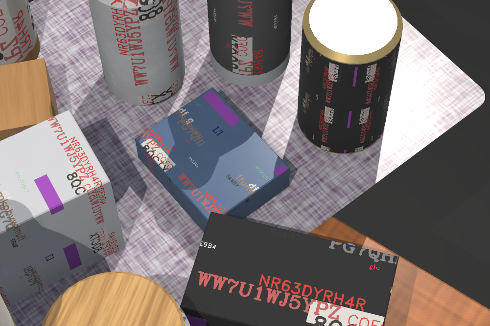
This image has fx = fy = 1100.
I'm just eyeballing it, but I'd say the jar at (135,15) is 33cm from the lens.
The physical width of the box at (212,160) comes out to 9cm.
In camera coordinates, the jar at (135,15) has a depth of 73cm.
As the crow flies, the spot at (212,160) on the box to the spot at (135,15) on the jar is 12cm.
